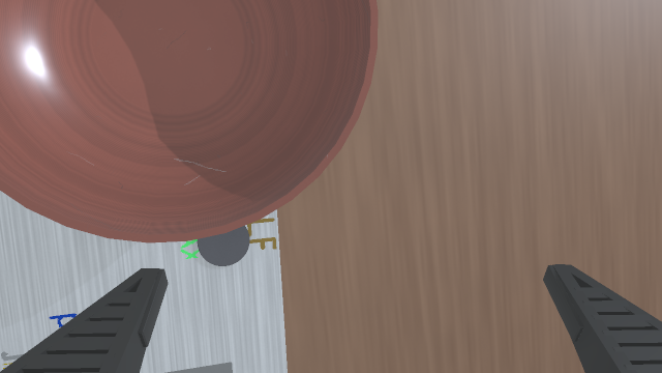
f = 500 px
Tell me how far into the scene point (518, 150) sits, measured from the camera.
approx. 281 millimeters
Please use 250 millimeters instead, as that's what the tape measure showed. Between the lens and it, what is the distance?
250 millimeters
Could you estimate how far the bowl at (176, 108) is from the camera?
approx. 202 millimeters
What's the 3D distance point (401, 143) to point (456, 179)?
approx. 34 millimeters
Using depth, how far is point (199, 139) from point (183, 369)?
approx. 101 millimeters
